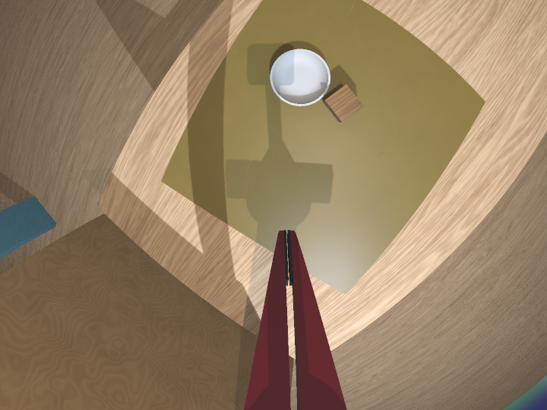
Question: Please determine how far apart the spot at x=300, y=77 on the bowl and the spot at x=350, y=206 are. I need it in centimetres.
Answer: 21.5 cm

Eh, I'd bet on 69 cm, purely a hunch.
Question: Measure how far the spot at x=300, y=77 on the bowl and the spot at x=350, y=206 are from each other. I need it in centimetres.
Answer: 21.5 cm

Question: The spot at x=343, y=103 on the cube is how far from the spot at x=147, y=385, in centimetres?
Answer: 53.7 cm

